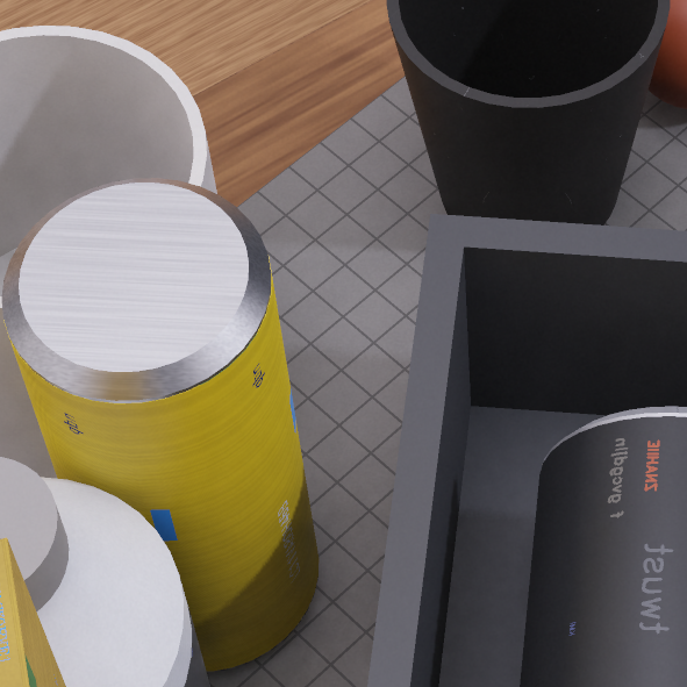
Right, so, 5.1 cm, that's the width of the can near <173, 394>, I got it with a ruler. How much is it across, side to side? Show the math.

True size ≈ 5.1 cm (given)
There's nothing to calculate: the width is 5.1 cm.
